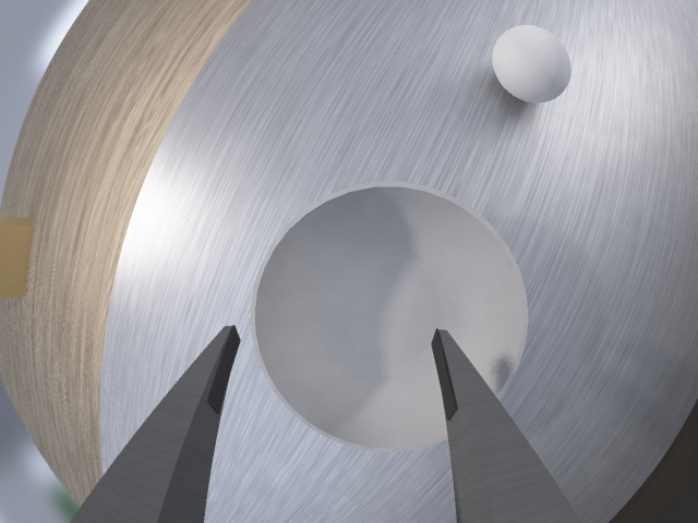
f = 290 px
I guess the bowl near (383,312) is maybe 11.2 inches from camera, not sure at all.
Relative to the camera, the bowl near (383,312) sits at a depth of 7.3 inches.
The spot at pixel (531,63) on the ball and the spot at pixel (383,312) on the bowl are 7.2 inches apart.
